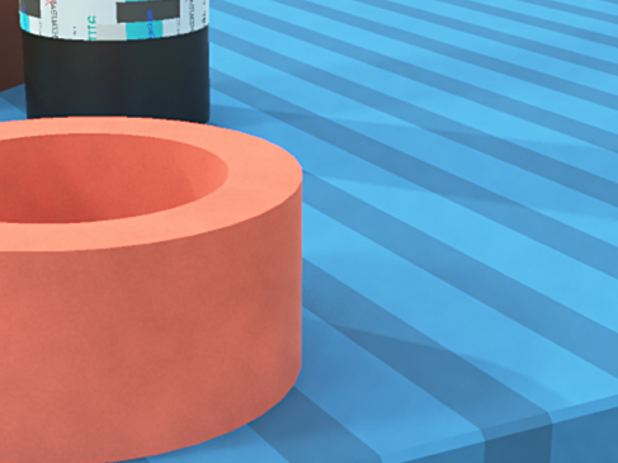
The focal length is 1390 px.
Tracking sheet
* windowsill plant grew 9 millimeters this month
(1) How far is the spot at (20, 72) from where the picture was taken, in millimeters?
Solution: ~638 millimeters
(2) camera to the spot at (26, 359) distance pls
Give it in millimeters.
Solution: ~284 millimeters
